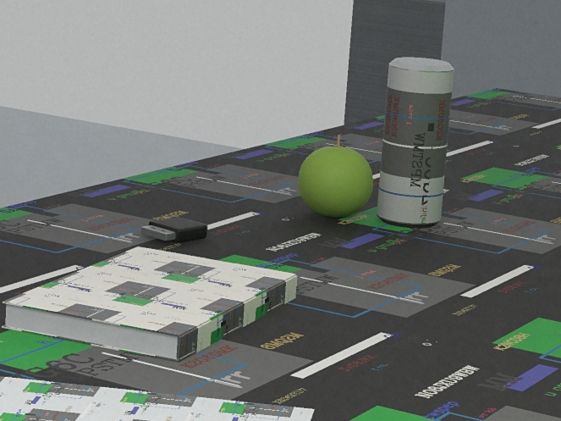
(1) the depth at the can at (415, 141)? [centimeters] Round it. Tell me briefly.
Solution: Close to 147 cm.
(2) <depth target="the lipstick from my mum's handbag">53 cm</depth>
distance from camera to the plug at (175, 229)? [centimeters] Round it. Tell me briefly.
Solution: About 138 cm.
